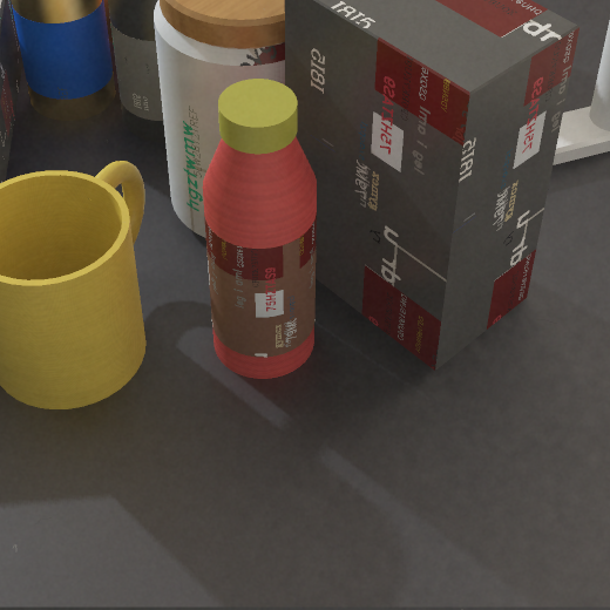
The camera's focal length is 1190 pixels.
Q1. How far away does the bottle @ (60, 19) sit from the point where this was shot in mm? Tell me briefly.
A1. Estimated at 608 millimeters.

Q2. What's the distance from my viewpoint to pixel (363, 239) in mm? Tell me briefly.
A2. Its depth is about 526 millimeters.

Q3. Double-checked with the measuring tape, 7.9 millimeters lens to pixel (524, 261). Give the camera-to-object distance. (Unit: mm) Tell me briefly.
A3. That 7.9 millimeters doesn't fit this picture. I'd estimate 541 millimeters.

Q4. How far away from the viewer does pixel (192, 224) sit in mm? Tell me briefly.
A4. Close to 587 millimeters.

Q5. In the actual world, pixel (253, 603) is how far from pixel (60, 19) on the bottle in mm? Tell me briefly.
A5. Close to 315 millimeters.

